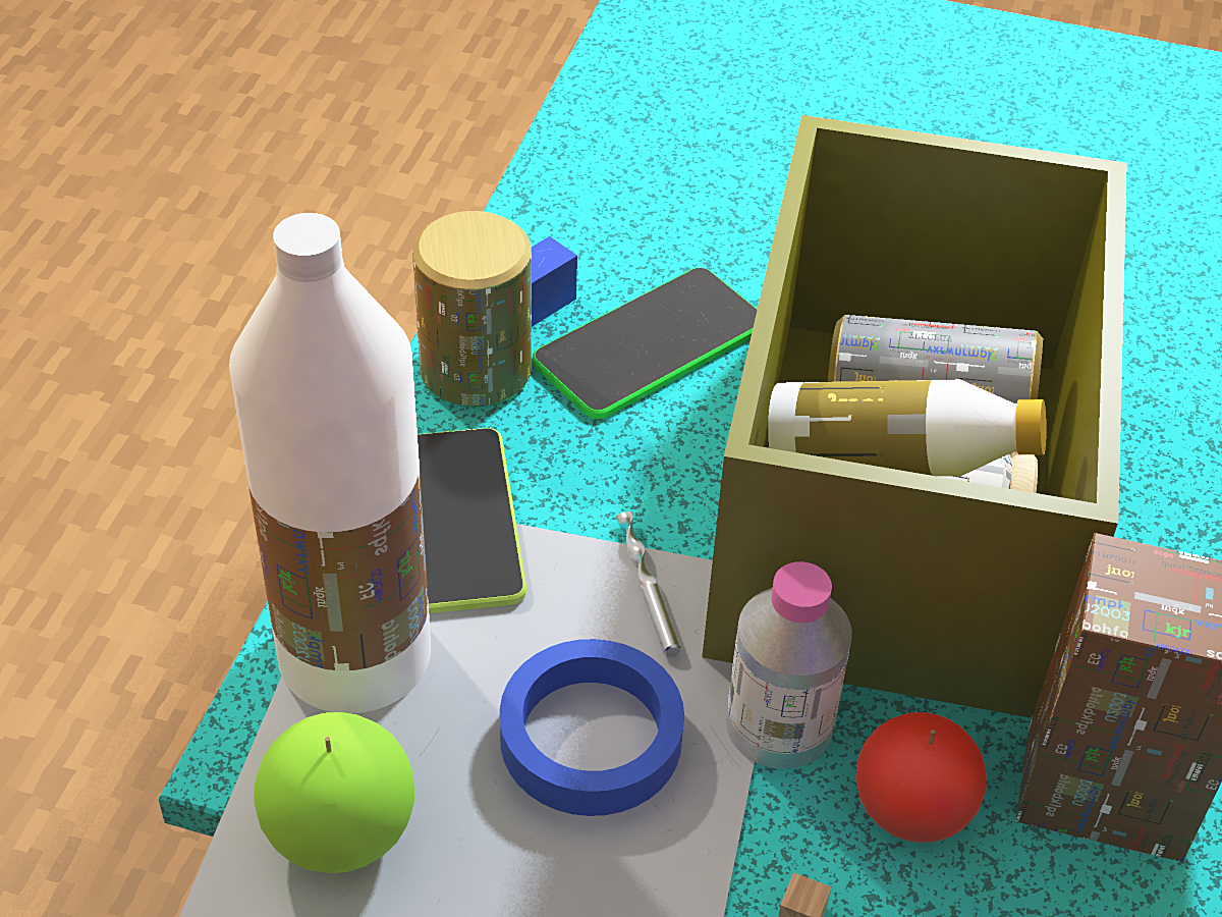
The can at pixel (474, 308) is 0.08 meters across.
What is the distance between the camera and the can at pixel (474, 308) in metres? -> 1.264 meters
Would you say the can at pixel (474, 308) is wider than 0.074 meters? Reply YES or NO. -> YES
